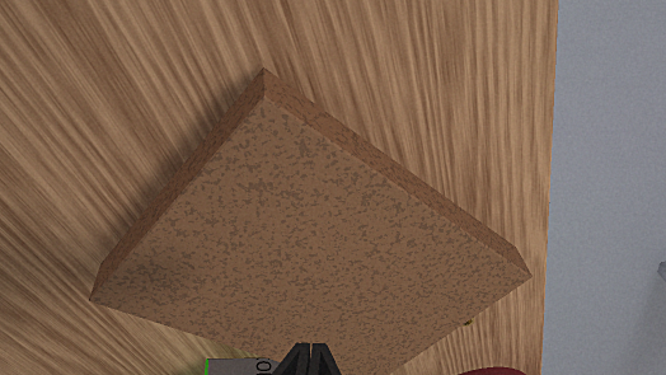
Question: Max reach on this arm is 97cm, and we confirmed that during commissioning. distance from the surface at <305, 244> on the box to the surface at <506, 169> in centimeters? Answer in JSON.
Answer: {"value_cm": 10.2}

